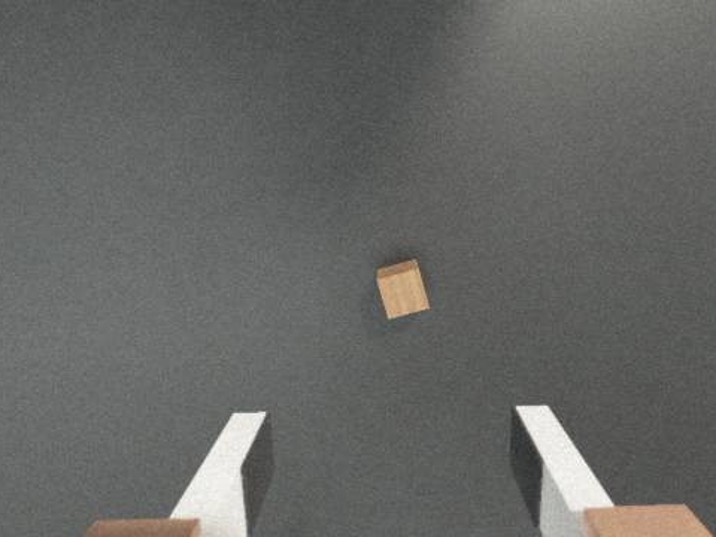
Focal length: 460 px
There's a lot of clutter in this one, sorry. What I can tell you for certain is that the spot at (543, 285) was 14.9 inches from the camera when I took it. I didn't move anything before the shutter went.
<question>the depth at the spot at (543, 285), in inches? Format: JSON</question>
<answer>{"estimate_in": 14.9}</answer>
